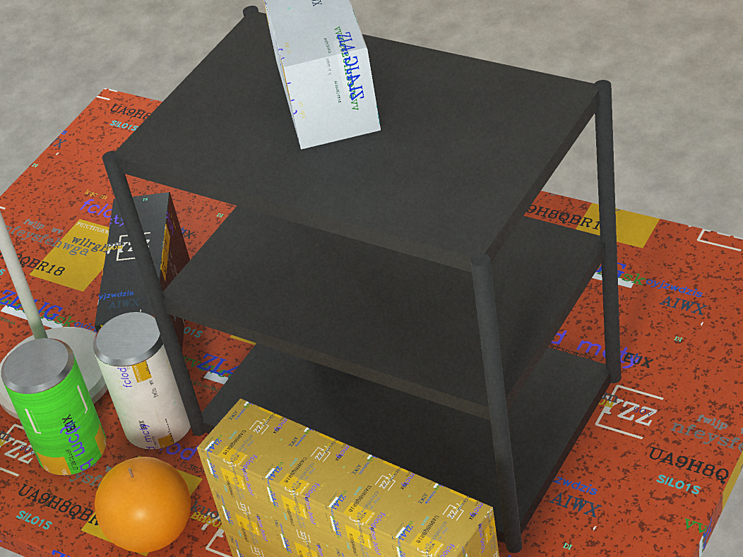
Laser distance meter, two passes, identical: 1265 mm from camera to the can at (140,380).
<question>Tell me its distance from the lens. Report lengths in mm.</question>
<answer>1265 mm.</answer>
